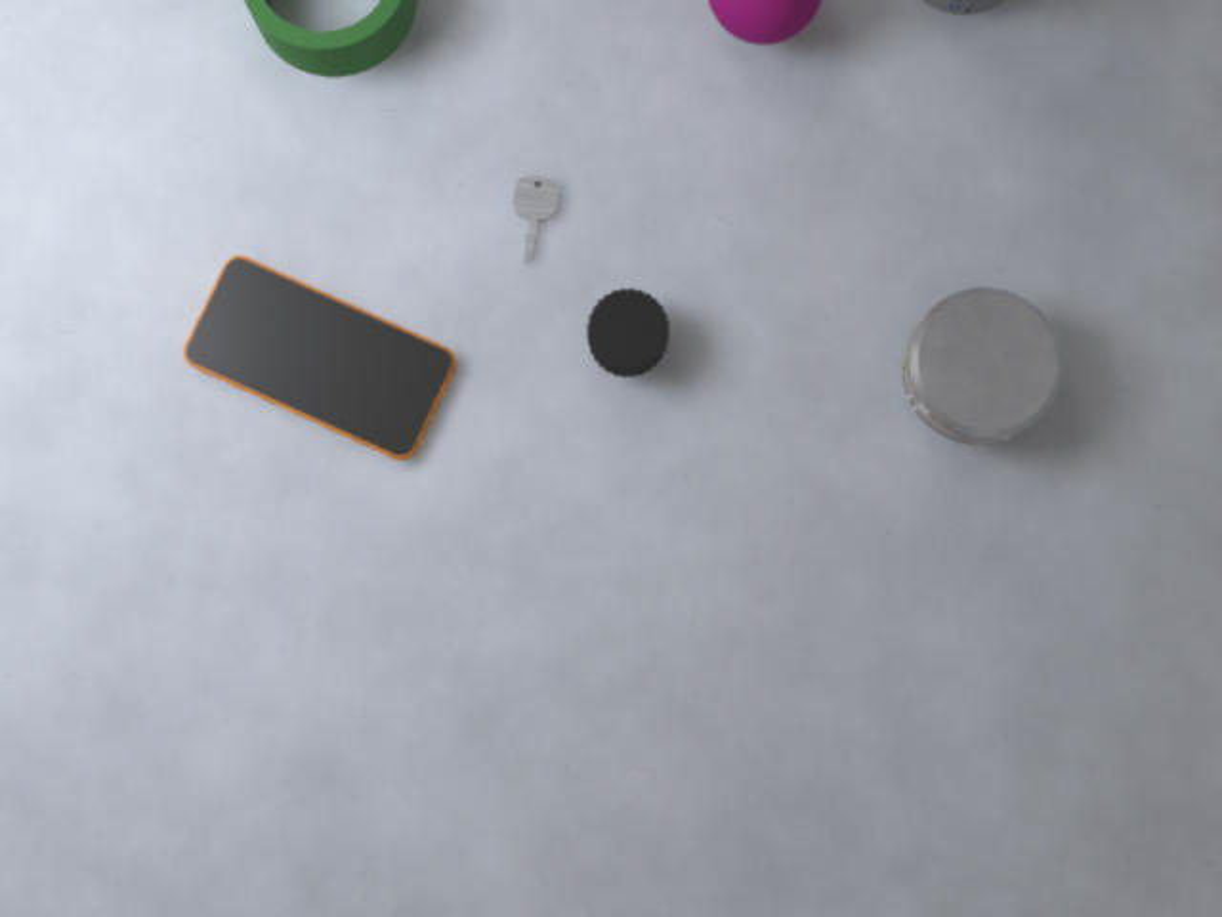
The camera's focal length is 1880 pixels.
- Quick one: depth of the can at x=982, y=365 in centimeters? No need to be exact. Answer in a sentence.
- Measured from the camera, the can at x=982, y=365 is 103 cm away.
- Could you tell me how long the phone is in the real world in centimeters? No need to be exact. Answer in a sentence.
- The true length of the phone, not its pixel size, is 14 cm.
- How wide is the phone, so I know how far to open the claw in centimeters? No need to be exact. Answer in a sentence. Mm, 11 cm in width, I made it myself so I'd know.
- The span of the phone from edge to edge is 11 cm.
